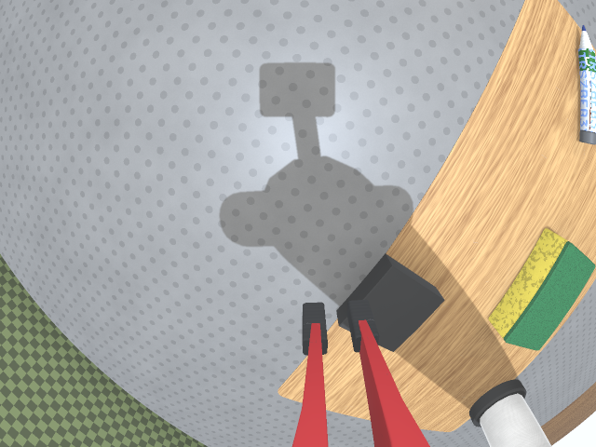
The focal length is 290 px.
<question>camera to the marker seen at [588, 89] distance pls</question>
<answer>Roughly 149 millimetres</answer>
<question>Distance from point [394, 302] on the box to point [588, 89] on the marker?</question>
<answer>Roughly 268 millimetres</answer>
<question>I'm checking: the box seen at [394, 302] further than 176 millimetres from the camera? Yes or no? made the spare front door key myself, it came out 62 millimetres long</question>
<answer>Yes</answer>
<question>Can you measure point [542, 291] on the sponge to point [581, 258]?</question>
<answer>Roughly 55 millimetres</answer>
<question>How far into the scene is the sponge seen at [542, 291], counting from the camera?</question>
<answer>Roughly 189 millimetres</answer>
